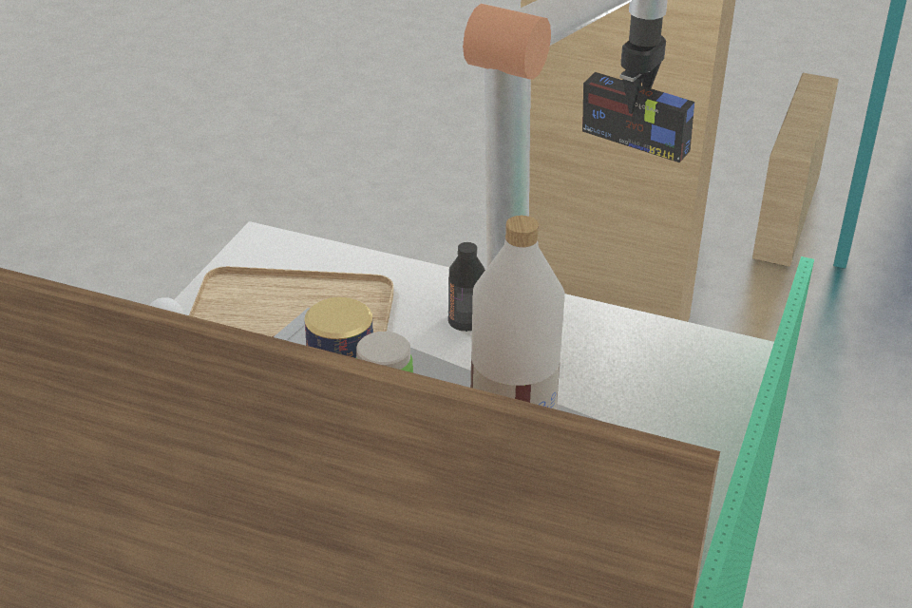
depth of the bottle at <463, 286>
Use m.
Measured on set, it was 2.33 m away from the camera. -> 2.33 m
